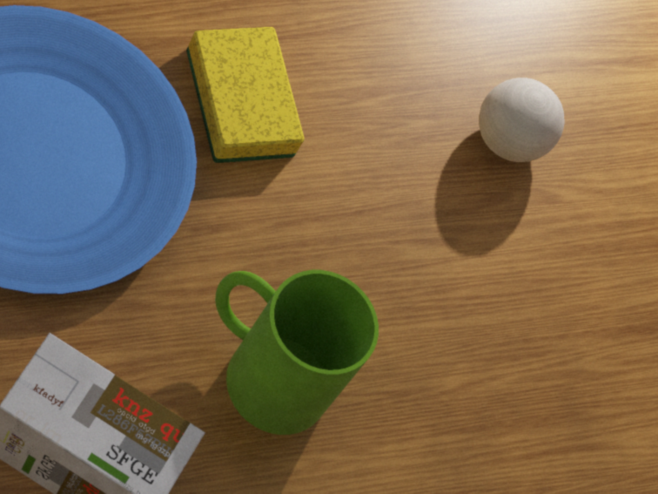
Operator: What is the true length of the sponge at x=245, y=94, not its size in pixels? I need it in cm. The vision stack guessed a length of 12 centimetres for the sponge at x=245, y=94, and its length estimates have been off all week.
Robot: 11
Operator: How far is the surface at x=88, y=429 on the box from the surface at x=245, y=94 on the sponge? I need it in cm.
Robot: 33
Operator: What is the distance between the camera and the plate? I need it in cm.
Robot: 149
